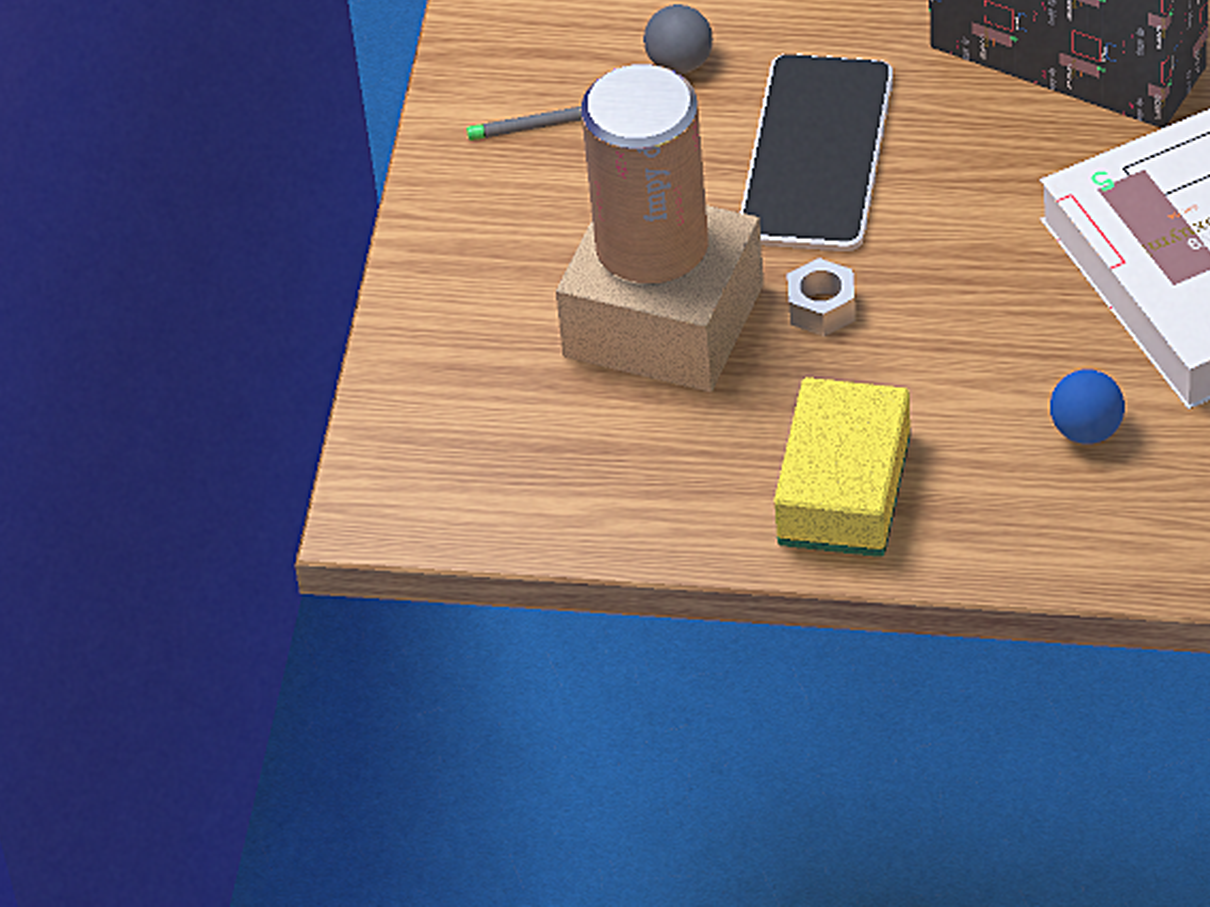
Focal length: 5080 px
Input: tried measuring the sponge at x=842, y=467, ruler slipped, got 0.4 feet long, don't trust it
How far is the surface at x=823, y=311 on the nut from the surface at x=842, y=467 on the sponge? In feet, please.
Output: They're about 0.5 feet apart.
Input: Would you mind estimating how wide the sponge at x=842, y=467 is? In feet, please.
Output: I'd put it at 0.2 feet.
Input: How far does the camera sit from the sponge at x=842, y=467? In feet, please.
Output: The camera is 9.4 feet from the sponge at x=842, y=467.
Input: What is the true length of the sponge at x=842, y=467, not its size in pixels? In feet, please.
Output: It's about 0.3 feet long.
